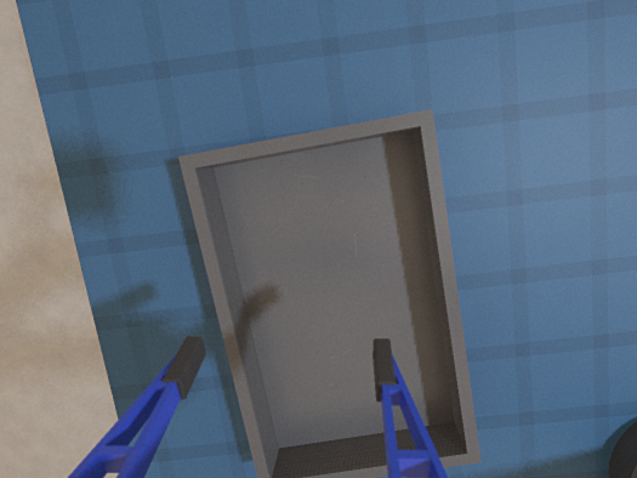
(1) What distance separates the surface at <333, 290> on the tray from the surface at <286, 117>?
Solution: about 4.3 in
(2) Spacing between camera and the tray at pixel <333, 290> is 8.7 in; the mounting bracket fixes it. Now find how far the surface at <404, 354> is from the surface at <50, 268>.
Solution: about 40.8 in
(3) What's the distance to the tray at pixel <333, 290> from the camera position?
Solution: 8.7 in
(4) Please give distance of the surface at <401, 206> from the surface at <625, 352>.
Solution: about 6.8 in
